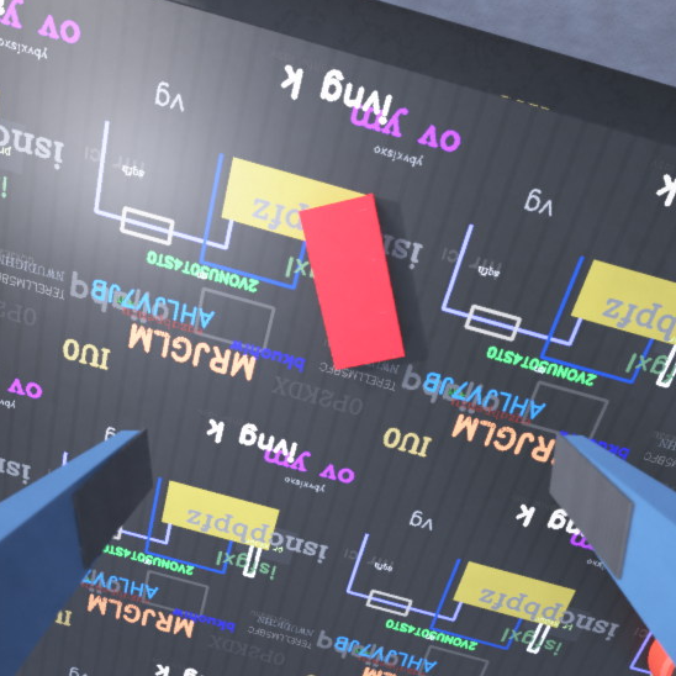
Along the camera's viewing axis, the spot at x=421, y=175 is 32.2 cm out.
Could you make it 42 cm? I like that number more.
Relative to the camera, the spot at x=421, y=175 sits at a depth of 32.2 cm.
